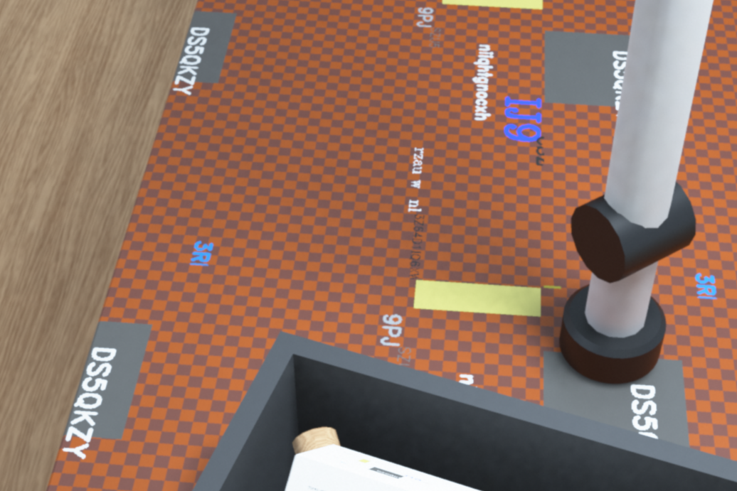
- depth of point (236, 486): 71.9 cm
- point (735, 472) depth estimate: 69.9 cm
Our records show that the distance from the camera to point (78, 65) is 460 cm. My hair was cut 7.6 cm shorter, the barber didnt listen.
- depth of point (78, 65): 460 cm
